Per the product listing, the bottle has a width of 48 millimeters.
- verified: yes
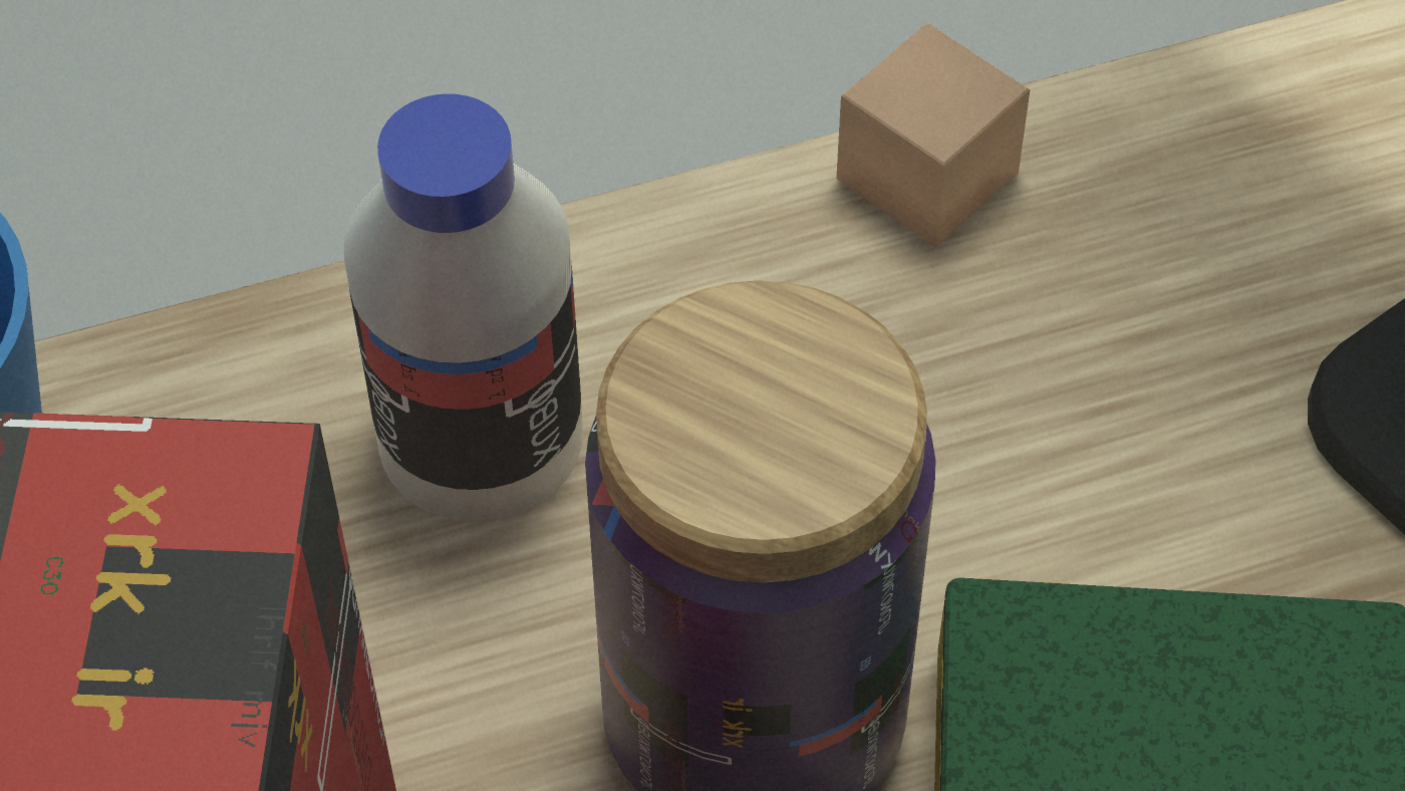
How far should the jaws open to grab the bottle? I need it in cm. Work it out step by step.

Actual span ≈ 4.8 cm, as given
No estimate is needed, so the answer is 4.8 cm.
